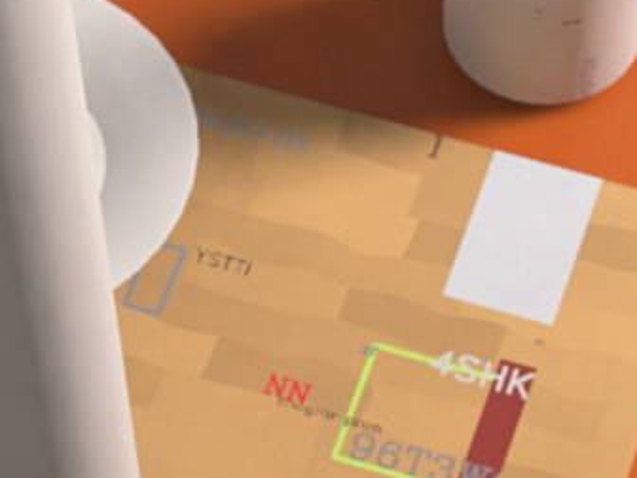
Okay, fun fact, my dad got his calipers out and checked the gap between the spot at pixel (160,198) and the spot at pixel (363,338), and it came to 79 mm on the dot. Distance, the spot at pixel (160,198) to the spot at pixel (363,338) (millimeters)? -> 79 mm.
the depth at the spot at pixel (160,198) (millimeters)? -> About 1075 mm.
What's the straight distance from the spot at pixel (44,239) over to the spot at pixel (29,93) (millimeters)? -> About 49 mm.
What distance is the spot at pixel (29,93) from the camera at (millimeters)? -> About 656 mm.
